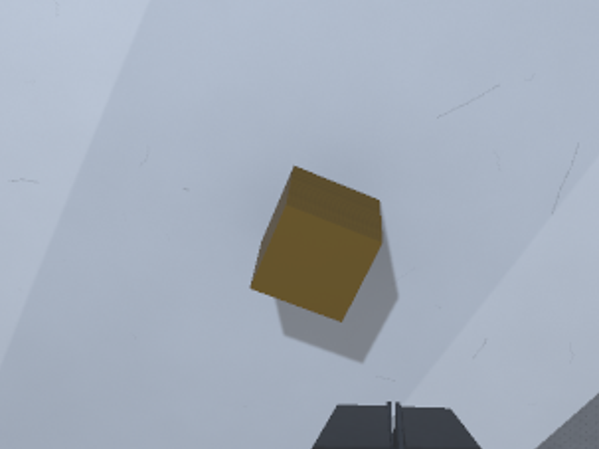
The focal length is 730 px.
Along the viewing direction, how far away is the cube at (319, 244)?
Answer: About 19.1 centimeters.
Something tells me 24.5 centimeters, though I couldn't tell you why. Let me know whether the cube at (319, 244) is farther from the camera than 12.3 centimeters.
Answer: Yes.
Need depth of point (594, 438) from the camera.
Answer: About 143.3 centimeters.
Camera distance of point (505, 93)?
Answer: About 19.8 centimeters.
